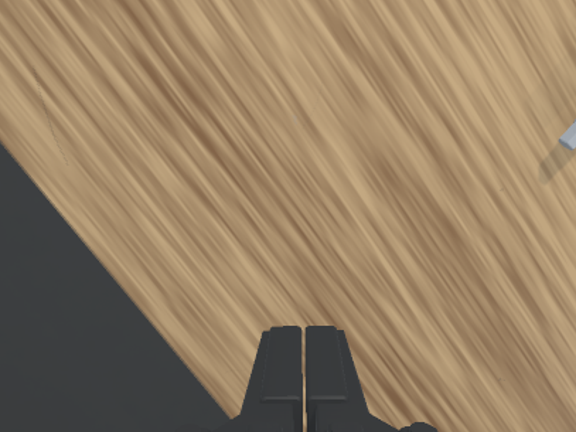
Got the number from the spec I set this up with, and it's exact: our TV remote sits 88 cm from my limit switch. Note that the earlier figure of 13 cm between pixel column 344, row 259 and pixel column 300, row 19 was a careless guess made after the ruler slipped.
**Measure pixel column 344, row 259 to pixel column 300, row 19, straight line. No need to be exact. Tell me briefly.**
About 11 cm.

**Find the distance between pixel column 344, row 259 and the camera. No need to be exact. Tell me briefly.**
Maybe 24 cm.

